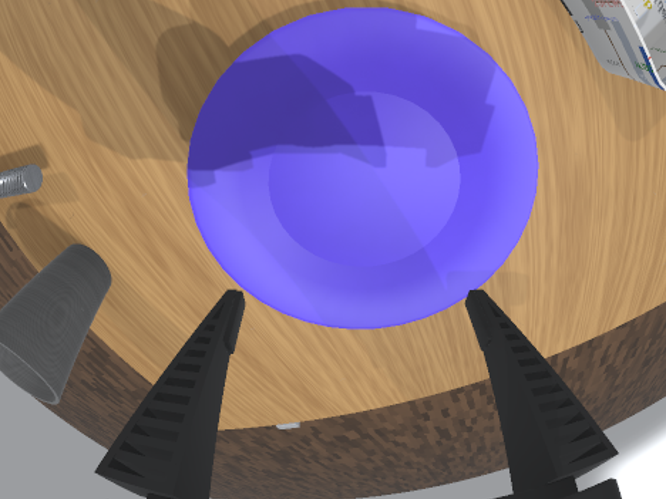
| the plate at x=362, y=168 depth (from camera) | 17.9 cm |
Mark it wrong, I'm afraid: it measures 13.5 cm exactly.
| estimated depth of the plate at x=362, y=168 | 13.5 cm |
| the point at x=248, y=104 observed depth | 11.2 cm |
